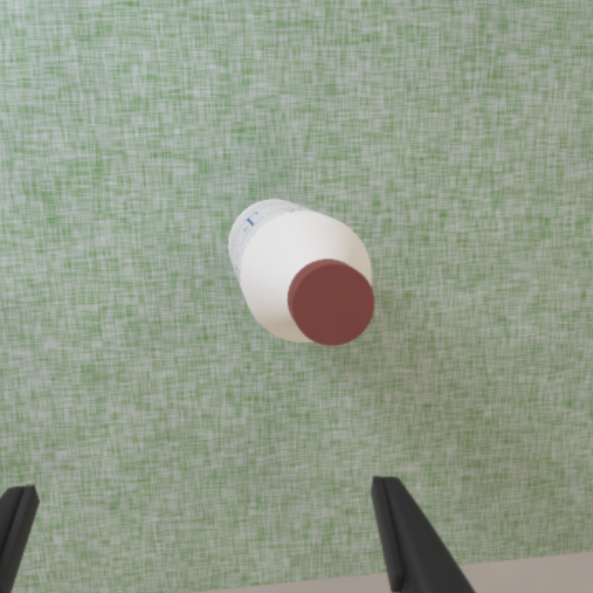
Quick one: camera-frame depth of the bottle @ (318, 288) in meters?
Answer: 0.225 meters
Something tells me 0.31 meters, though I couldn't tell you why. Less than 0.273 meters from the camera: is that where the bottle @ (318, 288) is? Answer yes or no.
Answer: yes
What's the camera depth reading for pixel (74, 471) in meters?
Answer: 0.404 meters
